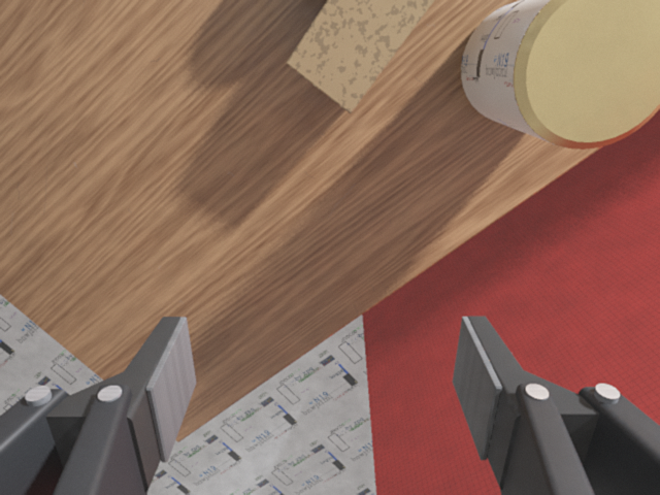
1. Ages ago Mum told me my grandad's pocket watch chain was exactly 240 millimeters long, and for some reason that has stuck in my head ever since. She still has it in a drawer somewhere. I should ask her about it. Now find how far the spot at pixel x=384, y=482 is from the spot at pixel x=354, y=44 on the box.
roughly 649 millimeters
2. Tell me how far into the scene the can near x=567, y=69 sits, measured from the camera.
About 206 millimeters from the camera.
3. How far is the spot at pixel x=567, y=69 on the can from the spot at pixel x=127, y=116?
Straight line: 276 millimeters.
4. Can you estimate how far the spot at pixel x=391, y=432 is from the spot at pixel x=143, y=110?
Approximately 650 millimeters.
